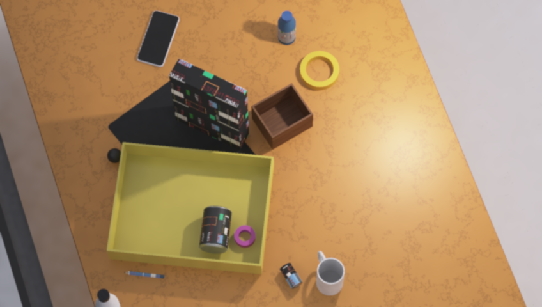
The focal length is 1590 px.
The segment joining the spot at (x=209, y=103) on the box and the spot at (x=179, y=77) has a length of 0.11 meters.
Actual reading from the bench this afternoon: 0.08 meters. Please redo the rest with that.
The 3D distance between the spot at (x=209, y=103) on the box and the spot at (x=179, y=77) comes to 0.08 meters.
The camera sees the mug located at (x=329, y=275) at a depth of 3.06 meters.
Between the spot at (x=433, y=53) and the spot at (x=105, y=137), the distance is 0.97 meters.
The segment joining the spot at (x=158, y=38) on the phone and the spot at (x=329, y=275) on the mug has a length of 0.6 meters.
